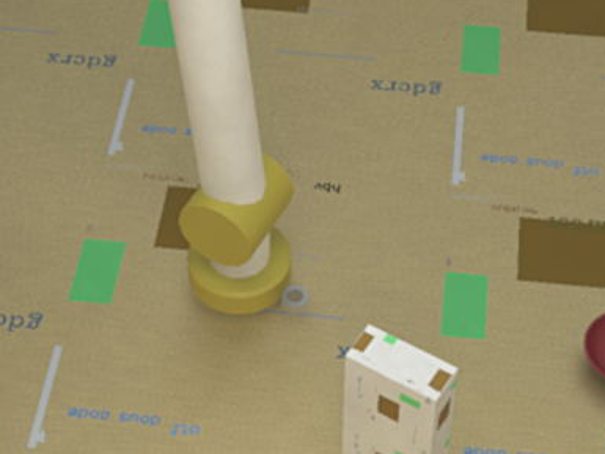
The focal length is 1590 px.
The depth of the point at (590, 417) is 1.54 meters.
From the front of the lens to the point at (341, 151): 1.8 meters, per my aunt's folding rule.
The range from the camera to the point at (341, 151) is 1.8 meters.
